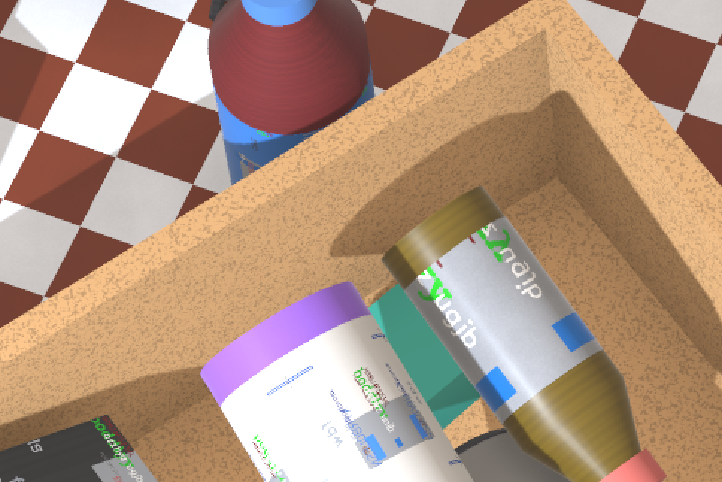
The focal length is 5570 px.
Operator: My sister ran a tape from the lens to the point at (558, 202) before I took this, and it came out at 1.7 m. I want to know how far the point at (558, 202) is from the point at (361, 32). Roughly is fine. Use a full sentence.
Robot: Measured in 3D, the distance from the point at (558, 202) to the point at (361, 32) is 0.1 m.
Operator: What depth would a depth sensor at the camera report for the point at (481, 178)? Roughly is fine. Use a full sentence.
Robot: The camera is separated from the point at (481, 178) by 1.7 m.
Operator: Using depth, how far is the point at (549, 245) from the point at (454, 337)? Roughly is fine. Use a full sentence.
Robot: The Euclidean distance from the point at (549, 245) to the point at (454, 337) measures 0.1 m.
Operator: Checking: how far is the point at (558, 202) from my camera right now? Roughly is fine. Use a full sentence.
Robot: Relative to the camera, the point at (558, 202) sits at a depth of 1.7 m.
